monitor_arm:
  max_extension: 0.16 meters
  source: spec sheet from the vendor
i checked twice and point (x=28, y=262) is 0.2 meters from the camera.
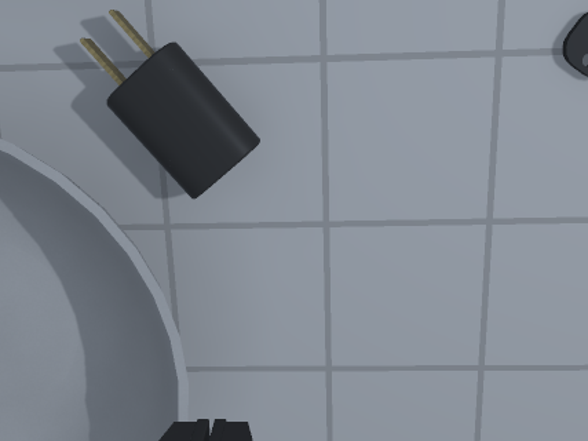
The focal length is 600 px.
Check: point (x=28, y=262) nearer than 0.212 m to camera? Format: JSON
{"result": true}
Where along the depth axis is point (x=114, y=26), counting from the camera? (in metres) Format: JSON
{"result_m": 0.181}
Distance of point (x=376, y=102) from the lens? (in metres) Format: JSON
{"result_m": 0.184}
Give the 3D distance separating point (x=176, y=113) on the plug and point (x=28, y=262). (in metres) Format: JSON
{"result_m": 0.077}
